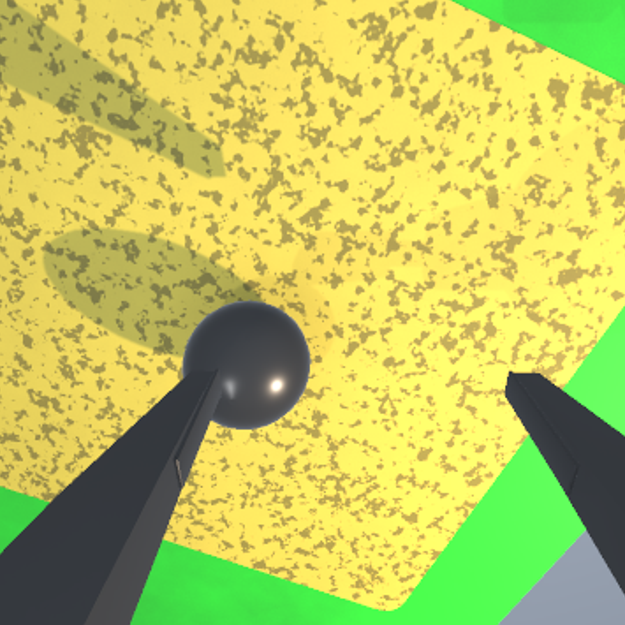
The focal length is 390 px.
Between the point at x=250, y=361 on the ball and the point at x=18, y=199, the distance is 14.1 centimeters.
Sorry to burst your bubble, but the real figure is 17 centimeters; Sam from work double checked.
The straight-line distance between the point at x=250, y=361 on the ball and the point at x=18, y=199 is 17 centimeters.
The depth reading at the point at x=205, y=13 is 17.9 centimeters.
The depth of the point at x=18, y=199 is 22.3 centimeters.
